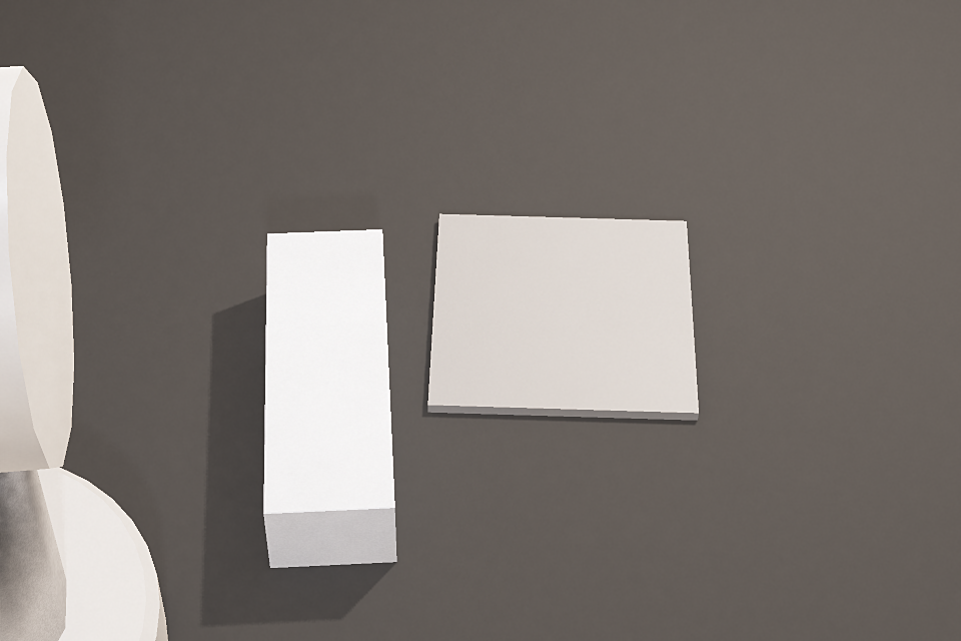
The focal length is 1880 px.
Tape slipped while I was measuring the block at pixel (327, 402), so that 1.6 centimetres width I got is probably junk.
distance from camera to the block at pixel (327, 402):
67.8 centimetres
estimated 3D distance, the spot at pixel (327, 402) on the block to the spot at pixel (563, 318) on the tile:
11.5 centimetres
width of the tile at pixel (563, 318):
10.3 centimetres
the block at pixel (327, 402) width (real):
4.5 centimetres
